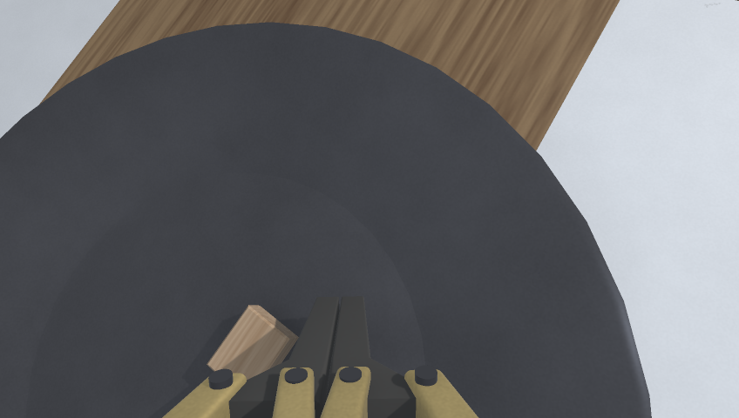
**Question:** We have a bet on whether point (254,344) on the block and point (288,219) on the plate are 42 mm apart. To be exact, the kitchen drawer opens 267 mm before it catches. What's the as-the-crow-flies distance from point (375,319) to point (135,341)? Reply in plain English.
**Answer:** Just about 89 mm.

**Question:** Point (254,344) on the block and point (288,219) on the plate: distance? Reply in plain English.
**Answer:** The distance is about 45 mm.

